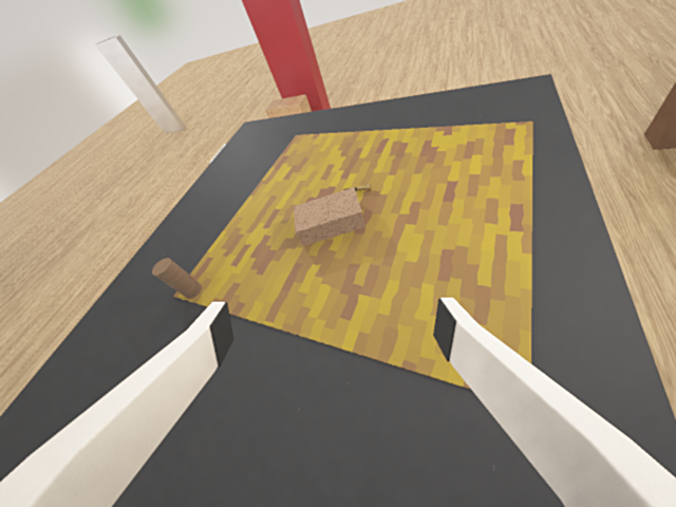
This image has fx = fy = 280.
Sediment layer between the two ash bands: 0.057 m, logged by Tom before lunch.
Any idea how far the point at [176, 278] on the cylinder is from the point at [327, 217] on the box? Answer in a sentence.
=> A string stretched from the point at [176, 278] on the cylinder to the point at [327, 217] on the box would measure 0.216 m.
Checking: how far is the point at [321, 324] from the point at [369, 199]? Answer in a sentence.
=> Measured in 3D, the distance from the point at [321, 324] to the point at [369, 199] is 0.208 m.
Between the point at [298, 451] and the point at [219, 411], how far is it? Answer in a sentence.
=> As the crow flies, the point at [219, 411] to the point at [298, 451] is 0.099 m.
